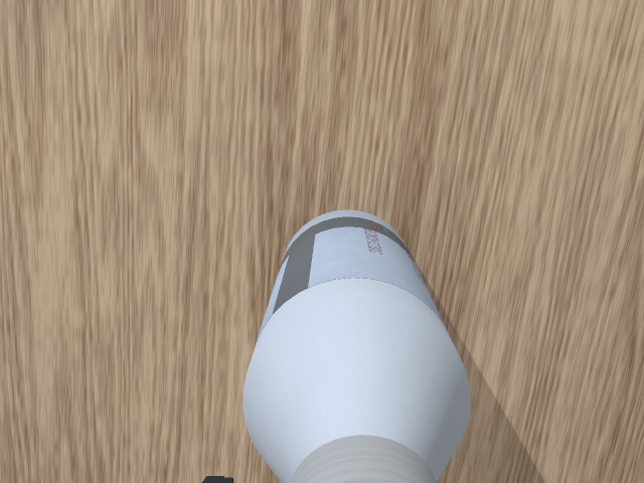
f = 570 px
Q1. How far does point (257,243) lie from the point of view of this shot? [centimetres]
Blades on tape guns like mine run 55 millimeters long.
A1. Around 25.2 centimeters.

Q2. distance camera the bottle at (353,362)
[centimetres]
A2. I'd say 12.5 centimeters.

